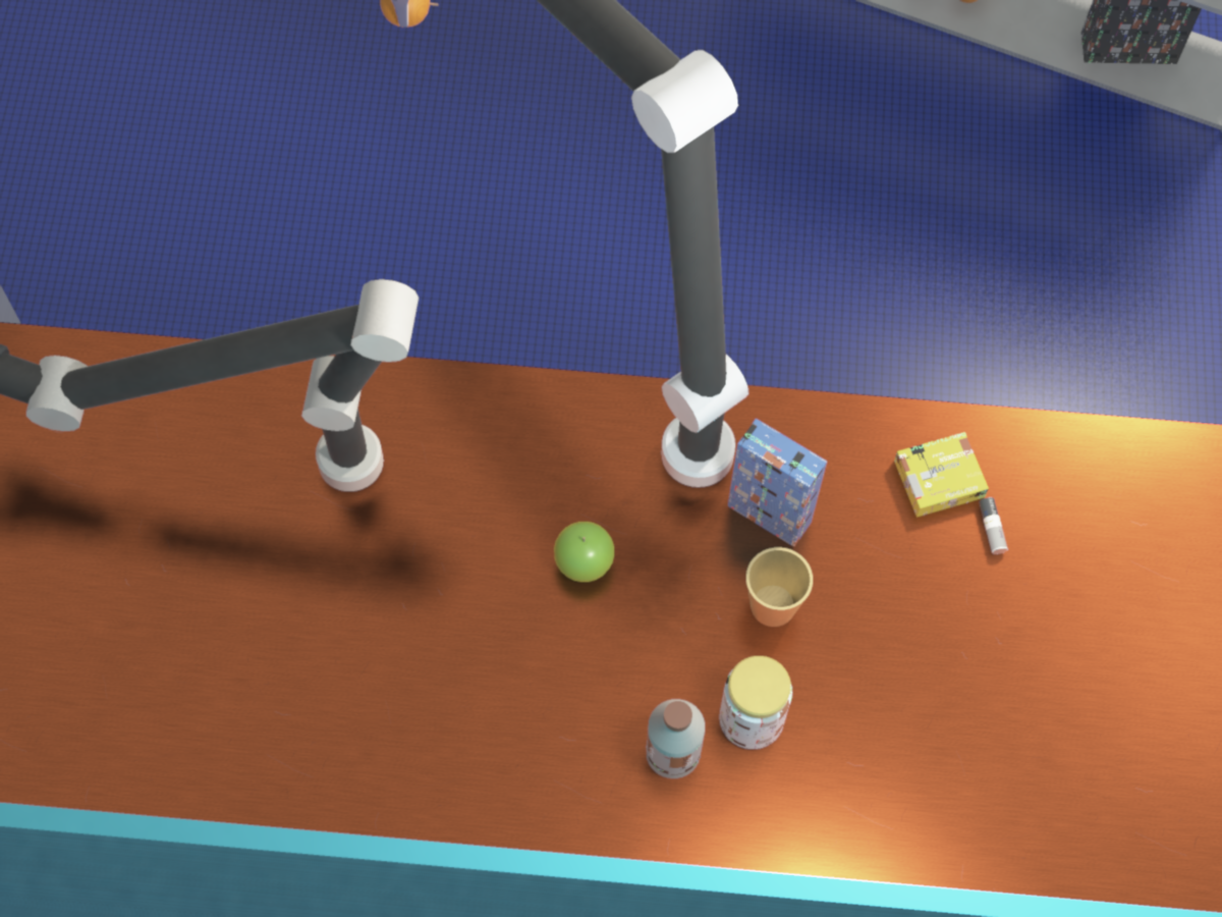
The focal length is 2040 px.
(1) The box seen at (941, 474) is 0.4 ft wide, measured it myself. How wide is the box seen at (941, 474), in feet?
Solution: 0.4 ft
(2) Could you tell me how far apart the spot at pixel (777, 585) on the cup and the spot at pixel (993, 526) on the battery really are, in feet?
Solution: 1.1 ft
